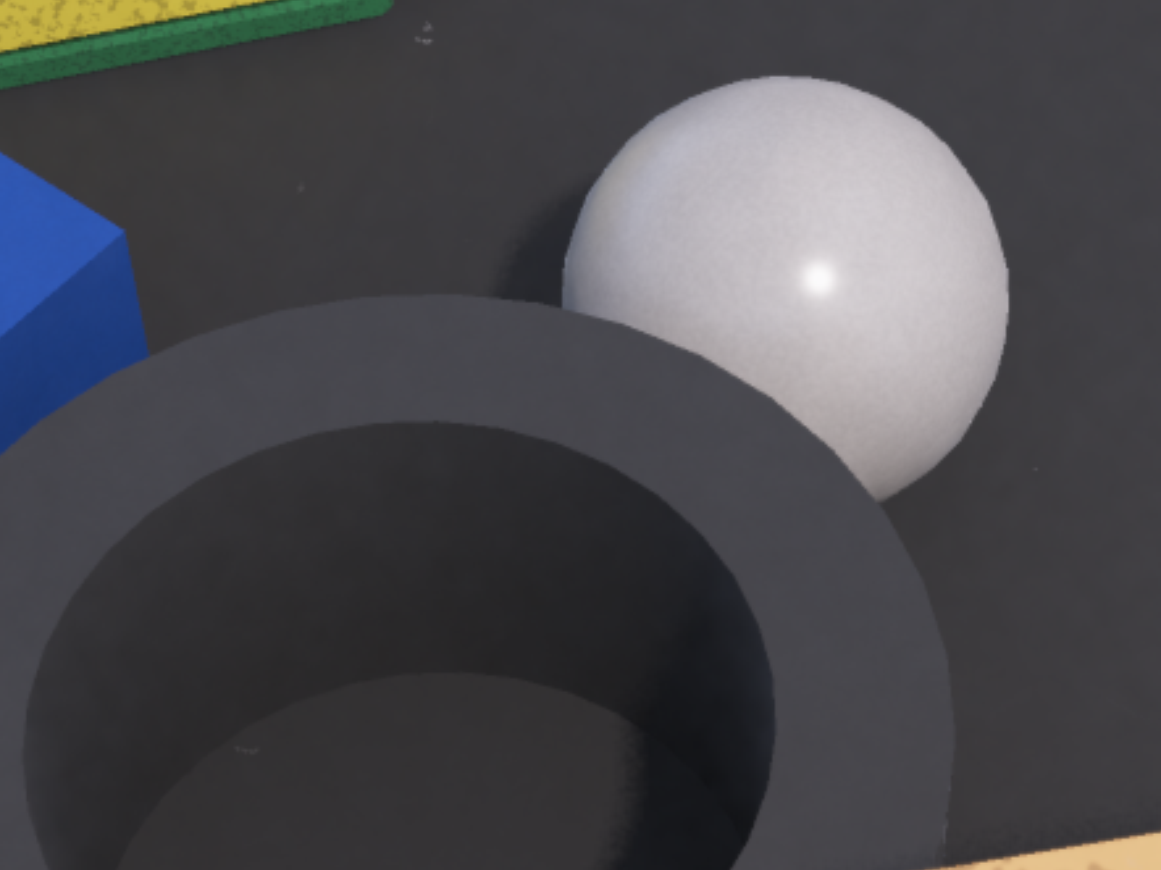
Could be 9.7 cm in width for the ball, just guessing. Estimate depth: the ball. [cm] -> 38.8 cm.
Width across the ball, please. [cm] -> 5.1 cm.
